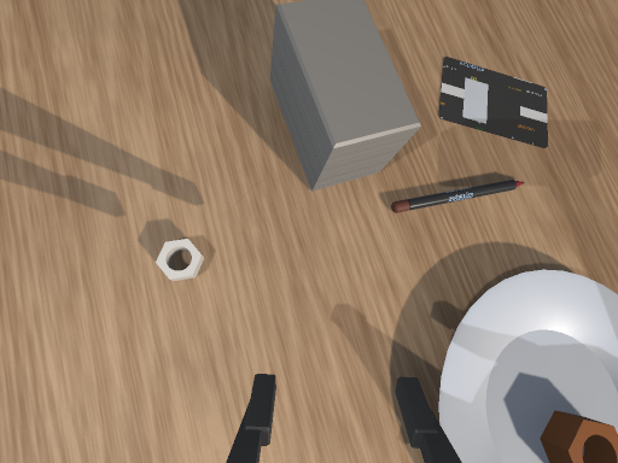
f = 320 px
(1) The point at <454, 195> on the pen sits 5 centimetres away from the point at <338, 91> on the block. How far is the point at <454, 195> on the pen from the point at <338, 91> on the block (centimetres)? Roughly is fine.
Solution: 5 centimetres
